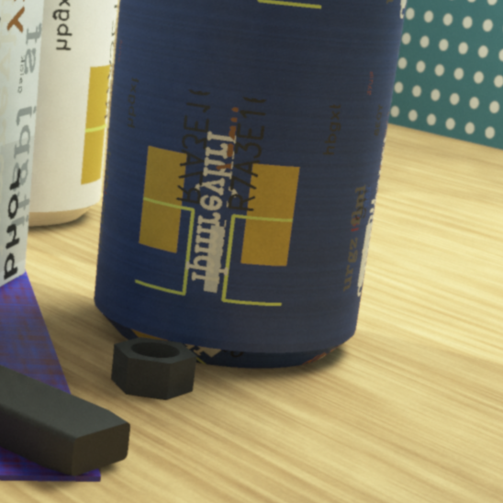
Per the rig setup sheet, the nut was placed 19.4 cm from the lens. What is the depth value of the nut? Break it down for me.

Depth = 19.4 cm, as given
No estimate is needed, so the answer is 19.4 cm.
